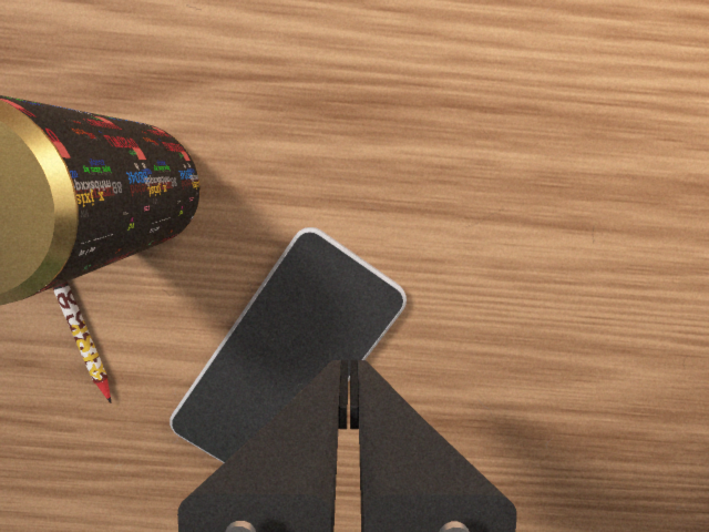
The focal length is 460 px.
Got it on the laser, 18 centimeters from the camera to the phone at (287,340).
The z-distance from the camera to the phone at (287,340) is 18 centimeters.
